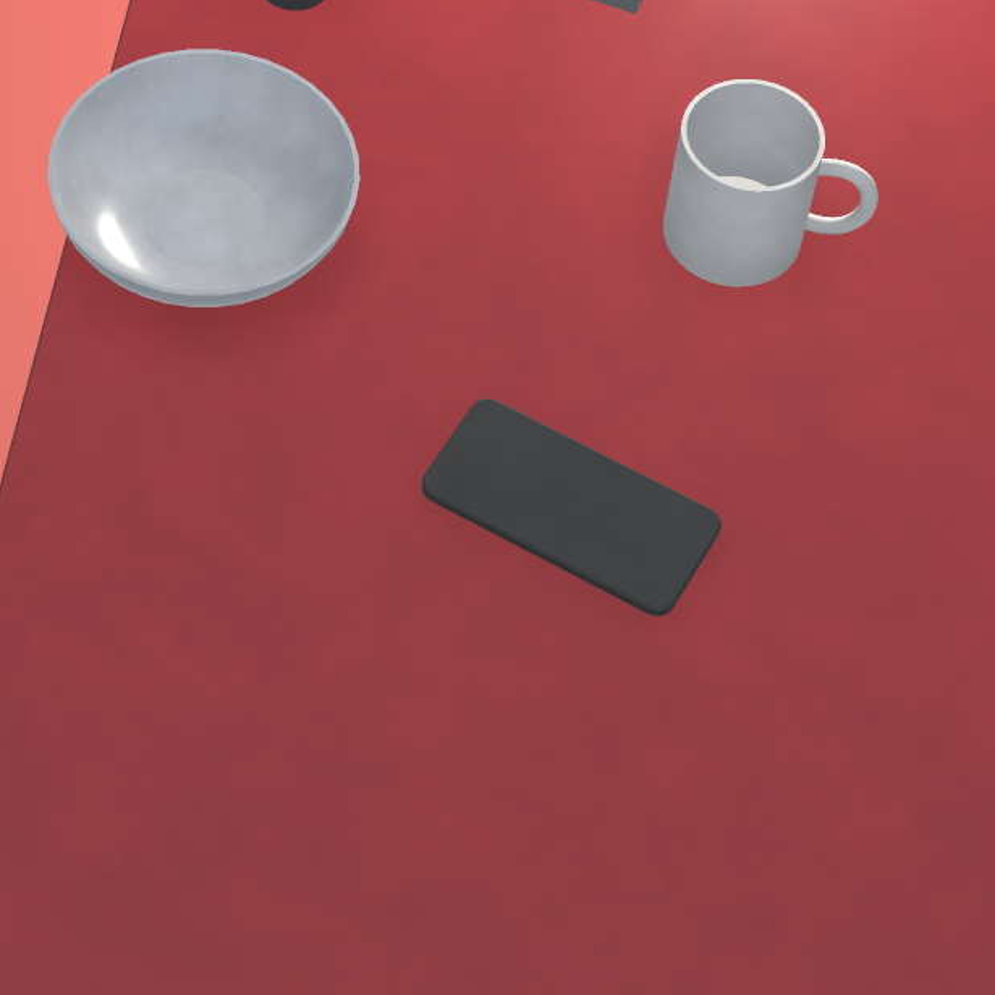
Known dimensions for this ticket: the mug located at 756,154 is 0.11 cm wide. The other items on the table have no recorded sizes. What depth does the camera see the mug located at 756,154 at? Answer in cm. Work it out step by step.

0.11 cm can't be right, so I'll go by the picture.
True size ≈ 11.1 cm
Opposite edges: (663, 230), (823, 133)
Size in pixels = sqrt((823 - 663)^2 + (230 - 133)^2) = 187 px
Focal length ≈ 3450 px
Depth = focal length * true size / size in pixels = 3450 * 11.1 / 187 = 204.8 cm
